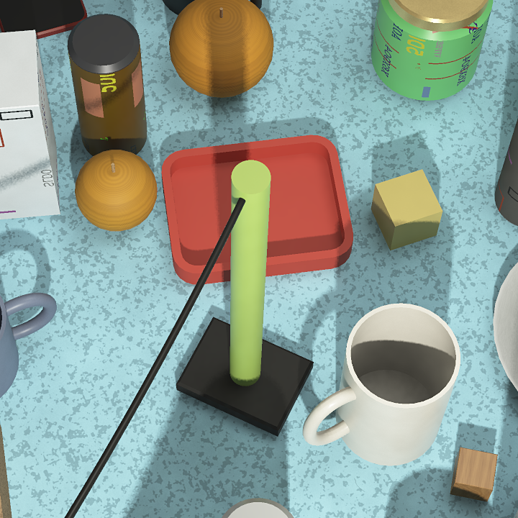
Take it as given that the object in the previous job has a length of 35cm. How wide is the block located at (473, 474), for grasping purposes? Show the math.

Distance ≈ 109.5 cm
Edge pixels: (453, 470), (493, 478)
Size in the image = √((493 - 453)² + (478 - 470)²) = 41 px
Focal length ≈ 1550 px
Physical size = distance × size in the image / focal length = 109.5 × 41 / 1550 = 2.9 cm
